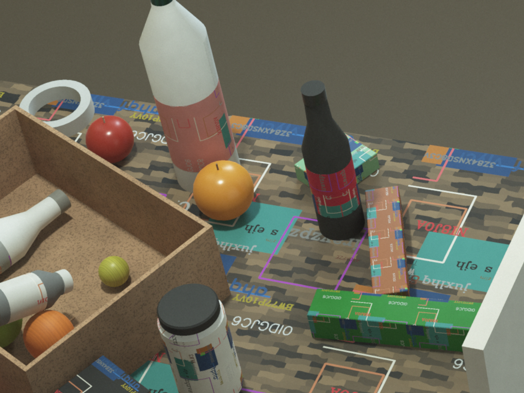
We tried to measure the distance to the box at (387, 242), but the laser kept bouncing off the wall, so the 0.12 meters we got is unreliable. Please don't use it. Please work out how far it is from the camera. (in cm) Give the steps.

True size ≈ 4.4 cm
Endpoints: (369, 244), (404, 241)
Size in pixels = √((404 − 369)² + (244 − 241)²) = 35 px
Focal length ≈ 2060 px
Distance = focal length × true size ÷ size in pixels = 2060 × 4.4 ÷ 35 = 259.0 cm
